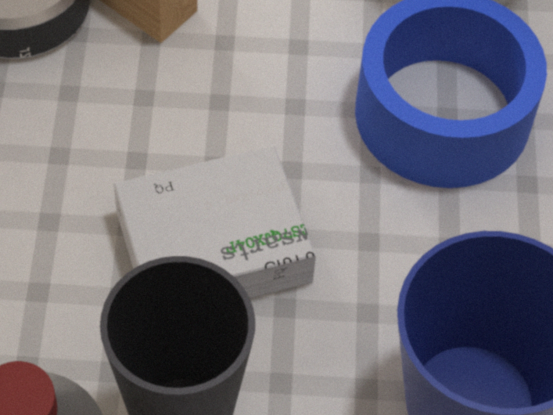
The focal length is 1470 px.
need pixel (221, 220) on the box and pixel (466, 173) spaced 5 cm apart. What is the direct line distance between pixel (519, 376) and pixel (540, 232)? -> Roughly 9 cm.
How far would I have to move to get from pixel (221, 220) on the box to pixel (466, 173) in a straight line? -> Roughly 14 cm.
